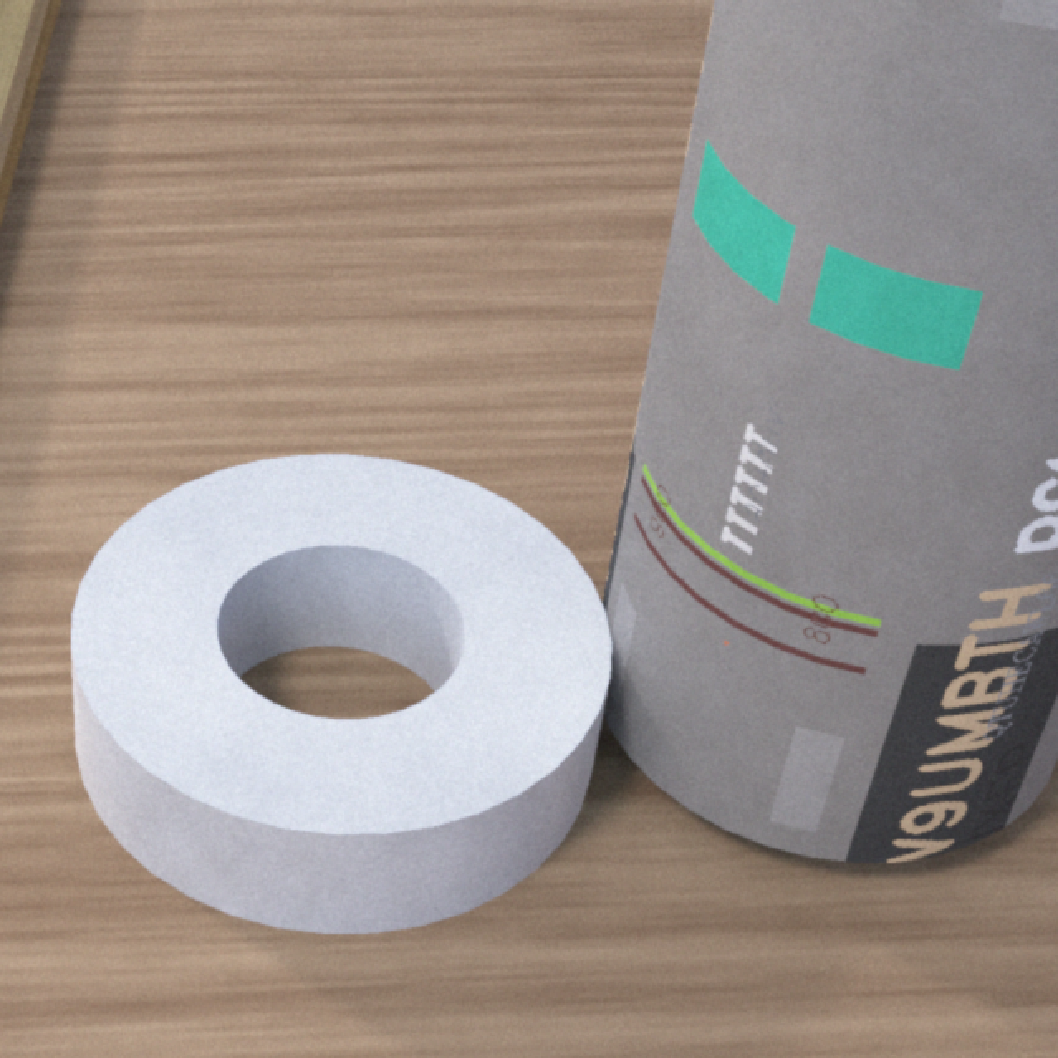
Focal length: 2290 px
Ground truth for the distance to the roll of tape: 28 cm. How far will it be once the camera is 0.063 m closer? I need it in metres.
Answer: 0.217 m
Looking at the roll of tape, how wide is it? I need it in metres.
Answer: 0.068 m
